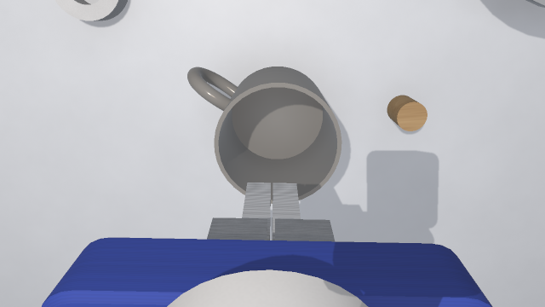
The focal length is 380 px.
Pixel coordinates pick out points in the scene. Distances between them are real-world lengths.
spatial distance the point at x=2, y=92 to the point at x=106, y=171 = 112 mm
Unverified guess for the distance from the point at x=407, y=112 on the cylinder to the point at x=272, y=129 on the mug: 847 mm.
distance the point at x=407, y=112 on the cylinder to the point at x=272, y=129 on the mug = 116 mm
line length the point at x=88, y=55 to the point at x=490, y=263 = 438 mm
